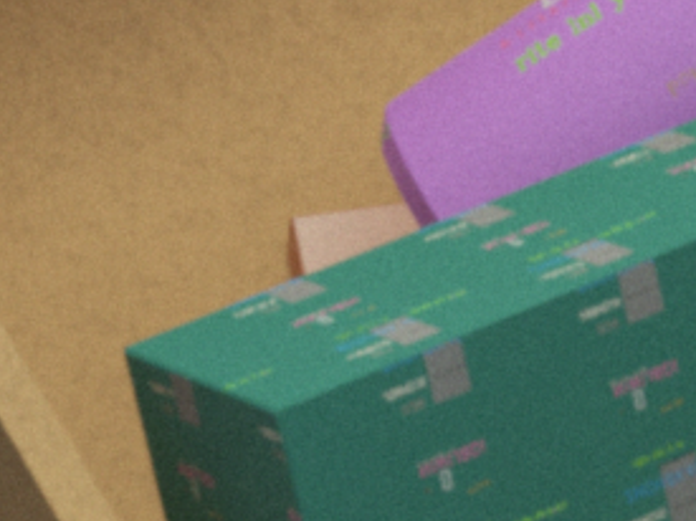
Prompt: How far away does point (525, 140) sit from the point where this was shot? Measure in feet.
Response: 5 feet, roughly.

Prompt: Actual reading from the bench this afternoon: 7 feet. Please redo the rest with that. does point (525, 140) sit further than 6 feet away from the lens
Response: yes

